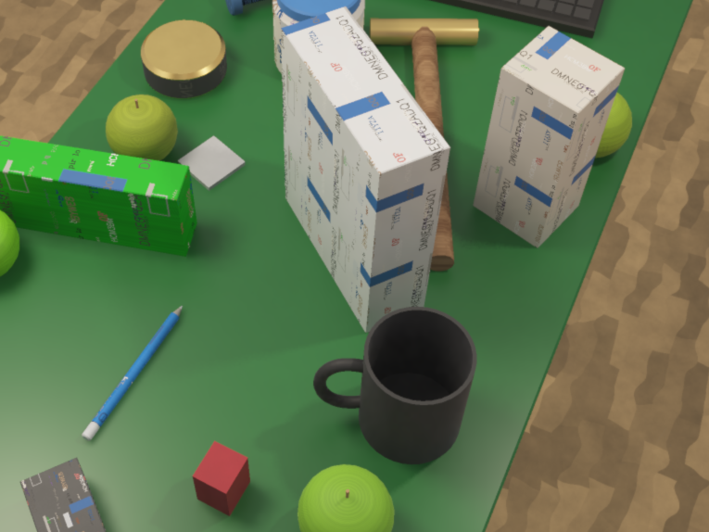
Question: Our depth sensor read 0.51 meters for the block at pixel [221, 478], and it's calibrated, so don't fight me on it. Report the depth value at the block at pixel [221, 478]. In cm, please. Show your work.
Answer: Distance from the camera ~ 51.0 cm (your figure)
No estimate is needed, so the answer is 51.0 cm.
